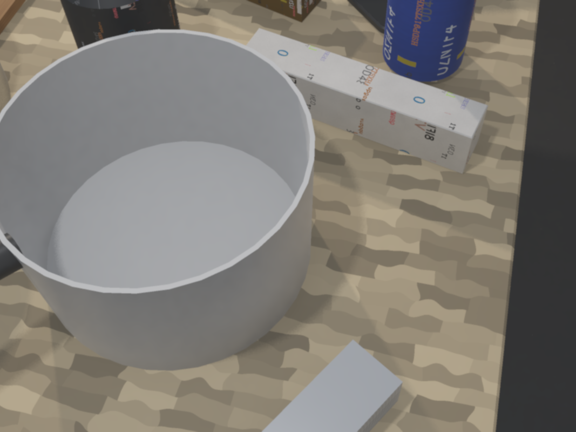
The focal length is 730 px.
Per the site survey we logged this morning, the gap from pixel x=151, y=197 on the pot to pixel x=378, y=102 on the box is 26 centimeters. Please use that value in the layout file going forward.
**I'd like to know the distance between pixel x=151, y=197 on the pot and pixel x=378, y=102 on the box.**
26 centimeters

